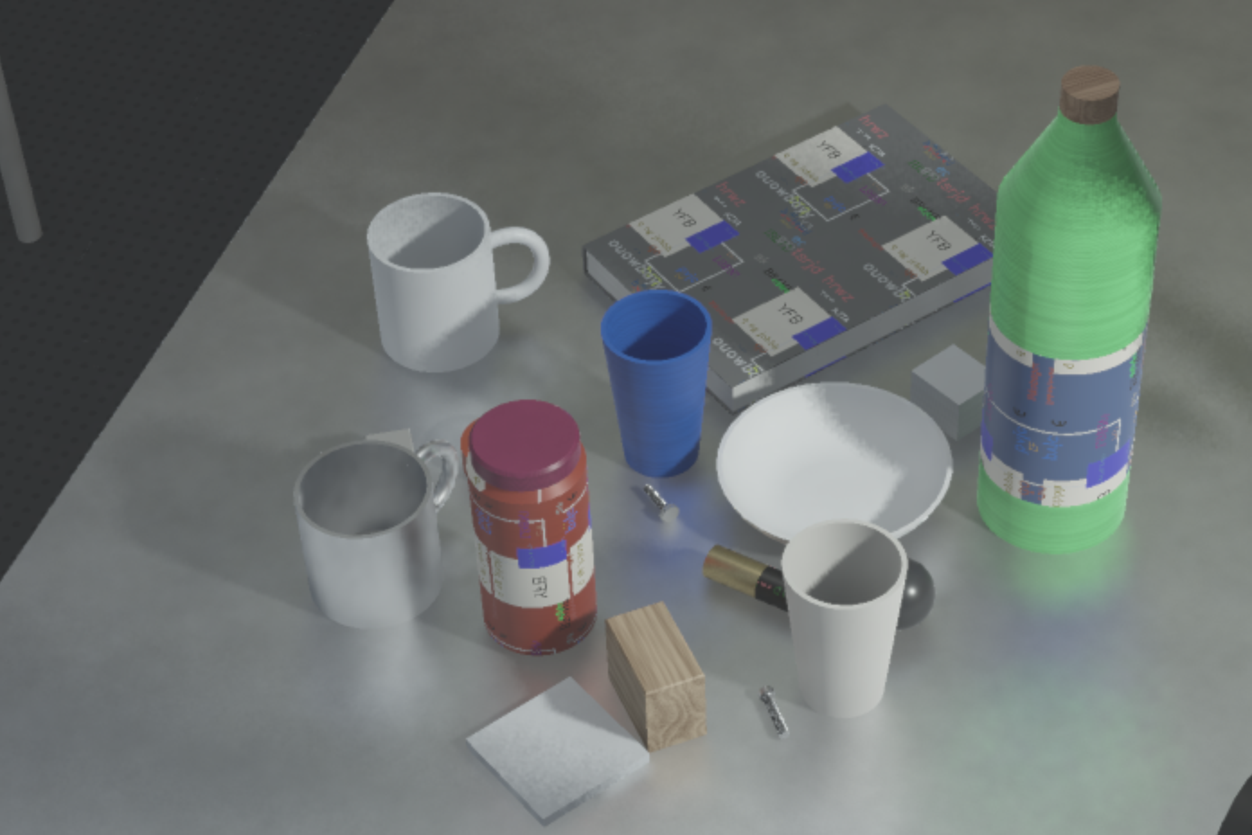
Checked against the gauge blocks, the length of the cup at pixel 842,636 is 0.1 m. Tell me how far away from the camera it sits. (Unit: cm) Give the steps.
Actual size ~ 10.0 cm (your figure)
Edges: (845, 519), (845, 717)
Size in pixels = 717 - 519 = 198 px
Focal length ~ 2850 px
Distance from the camera = focal length * actual size / size in pixels = 2850 * 10.0 / 198 = 143.9 cm
